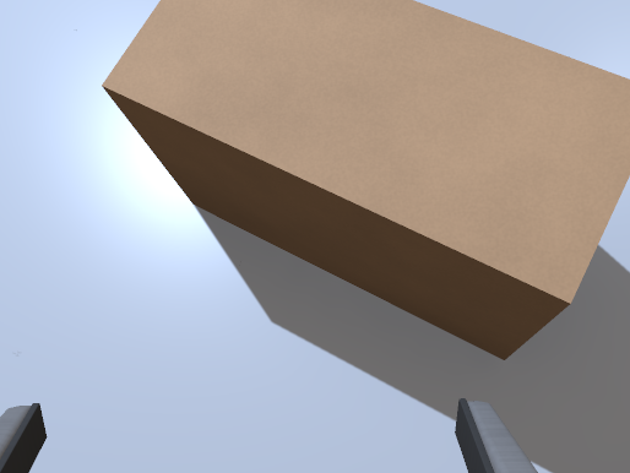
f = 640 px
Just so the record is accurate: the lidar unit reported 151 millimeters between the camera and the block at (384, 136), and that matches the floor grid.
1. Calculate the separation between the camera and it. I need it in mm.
151
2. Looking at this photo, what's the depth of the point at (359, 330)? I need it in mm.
219
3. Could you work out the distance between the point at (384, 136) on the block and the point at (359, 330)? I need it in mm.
87
